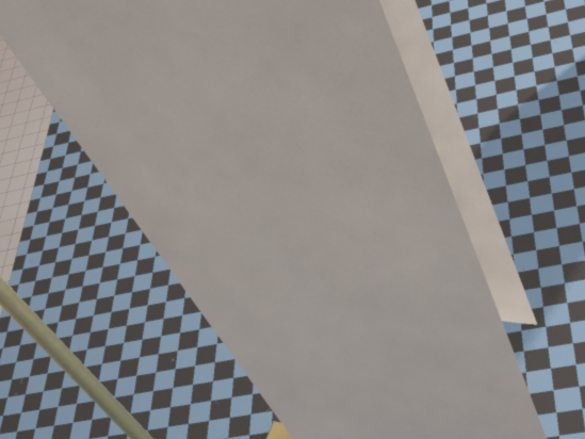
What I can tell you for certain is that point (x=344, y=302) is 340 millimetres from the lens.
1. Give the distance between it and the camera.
340 millimetres
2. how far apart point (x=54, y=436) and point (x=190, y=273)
441 millimetres
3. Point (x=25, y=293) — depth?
865 millimetres
